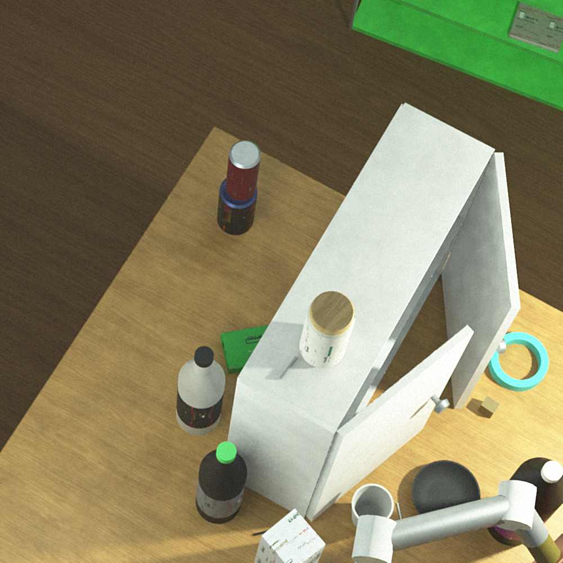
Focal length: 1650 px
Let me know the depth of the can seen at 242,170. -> Close to 273 centimetres.
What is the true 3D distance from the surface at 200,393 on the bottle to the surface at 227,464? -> About 16 centimetres apart.
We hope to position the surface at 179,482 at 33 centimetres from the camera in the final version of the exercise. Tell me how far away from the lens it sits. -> About 277 centimetres from the camera.
